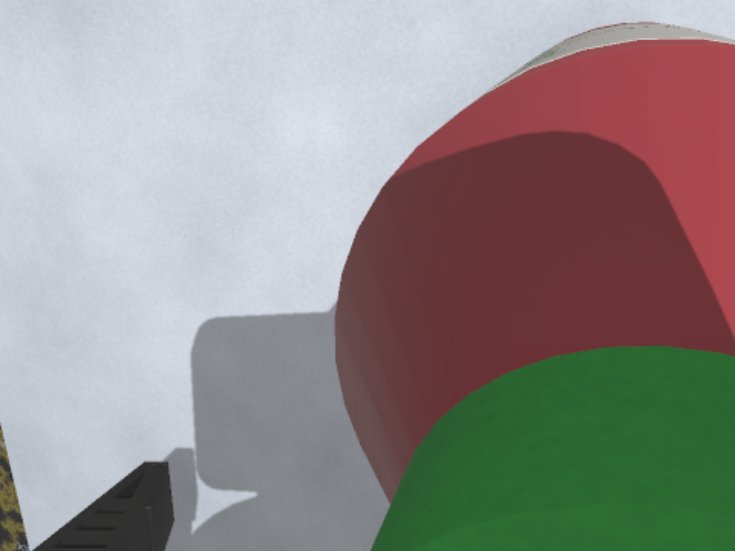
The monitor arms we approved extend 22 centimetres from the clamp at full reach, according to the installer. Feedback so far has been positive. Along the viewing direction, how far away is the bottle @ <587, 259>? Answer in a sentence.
Its depth is about 4.3 centimetres.
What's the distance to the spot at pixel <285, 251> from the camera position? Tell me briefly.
Maybe 16.9 centimetres.
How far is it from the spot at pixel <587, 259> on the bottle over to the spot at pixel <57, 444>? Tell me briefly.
Close to 21.3 centimetres.
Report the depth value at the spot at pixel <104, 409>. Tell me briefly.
About 20.5 centimetres.
